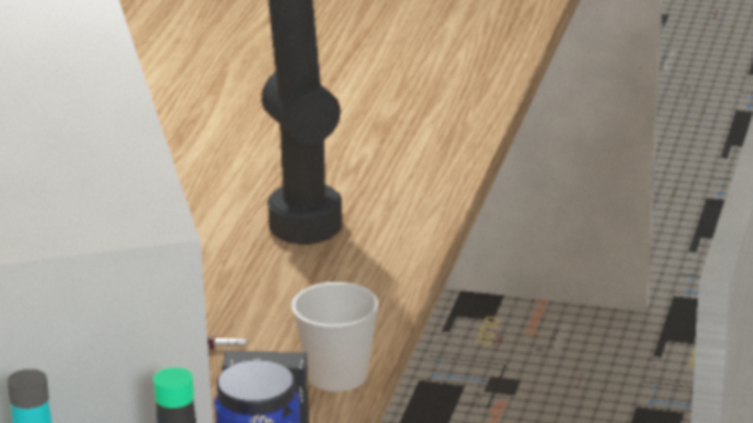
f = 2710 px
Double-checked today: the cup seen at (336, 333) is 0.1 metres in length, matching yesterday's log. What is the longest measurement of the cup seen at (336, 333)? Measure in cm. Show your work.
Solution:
True size = 10.0 cm (your figure)
So the length is 10.0 cm.
